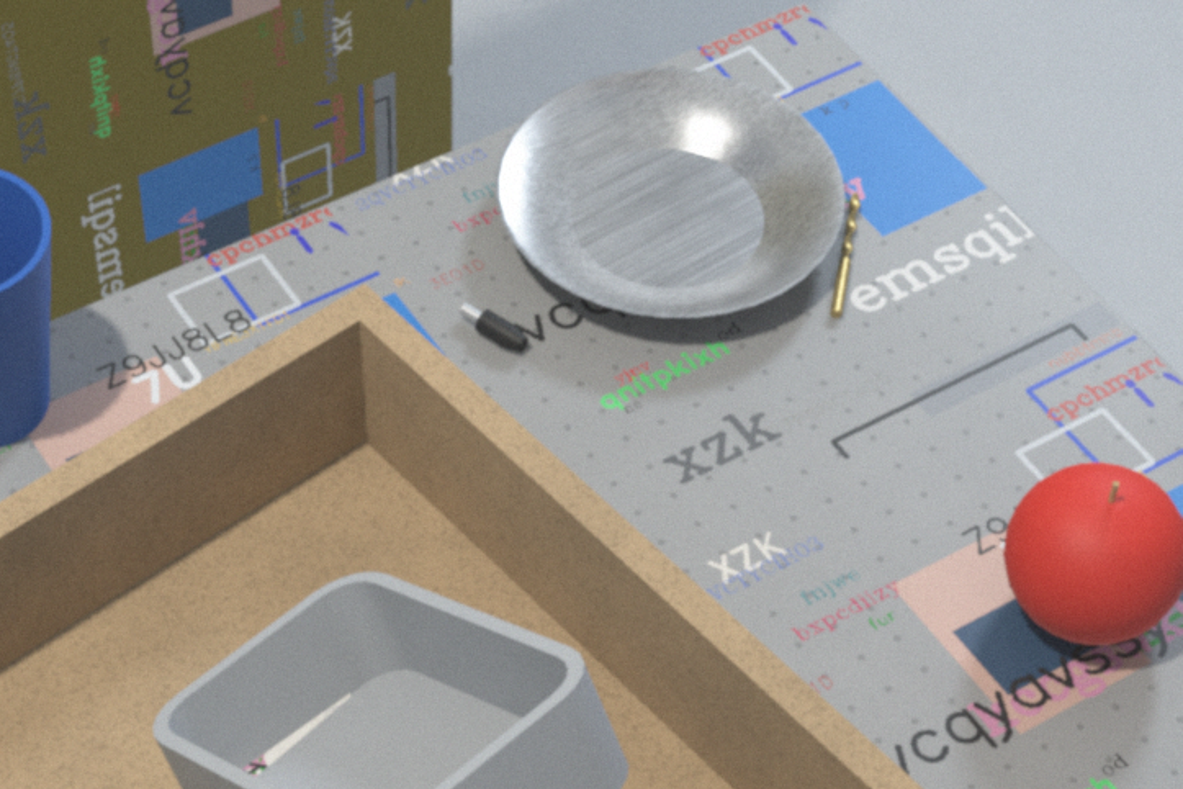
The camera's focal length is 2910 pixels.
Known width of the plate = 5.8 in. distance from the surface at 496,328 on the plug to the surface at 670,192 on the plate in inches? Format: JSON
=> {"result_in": 4.5}
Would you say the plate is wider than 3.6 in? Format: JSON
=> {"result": true}
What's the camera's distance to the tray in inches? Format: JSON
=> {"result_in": 39.5}
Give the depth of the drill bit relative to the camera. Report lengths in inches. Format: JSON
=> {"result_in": 48.5}
